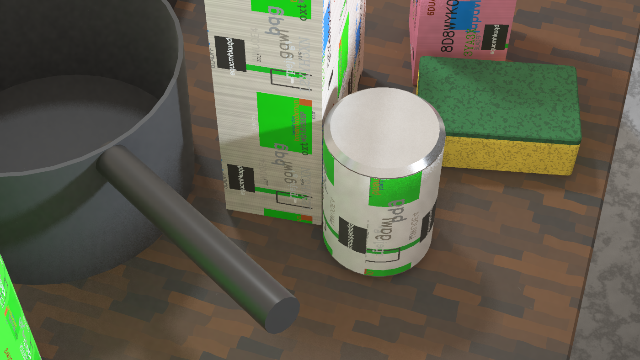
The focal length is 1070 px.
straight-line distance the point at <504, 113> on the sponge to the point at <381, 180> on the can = 16.1 cm
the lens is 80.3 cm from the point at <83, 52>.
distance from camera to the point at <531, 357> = 66.9 cm
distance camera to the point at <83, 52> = 80.3 cm
